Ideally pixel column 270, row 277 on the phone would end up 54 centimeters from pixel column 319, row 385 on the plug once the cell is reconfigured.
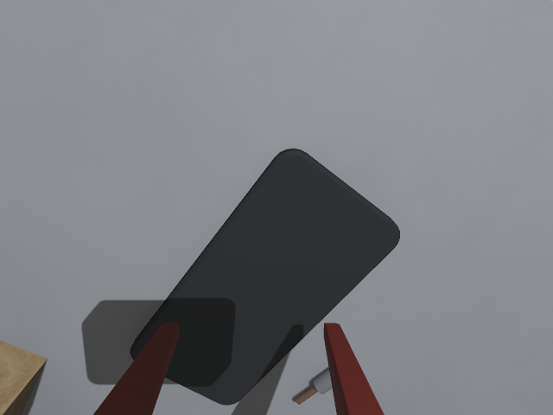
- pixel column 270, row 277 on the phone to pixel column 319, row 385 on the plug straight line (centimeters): 8
